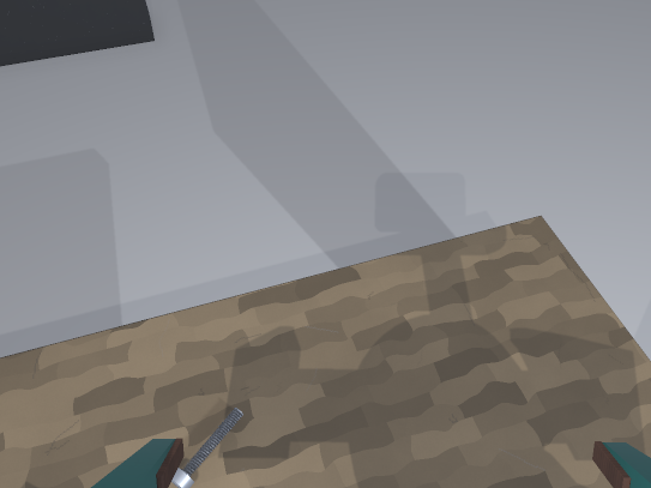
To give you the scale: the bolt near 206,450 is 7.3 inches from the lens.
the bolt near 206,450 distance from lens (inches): 7.3
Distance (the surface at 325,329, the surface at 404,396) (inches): 1.7
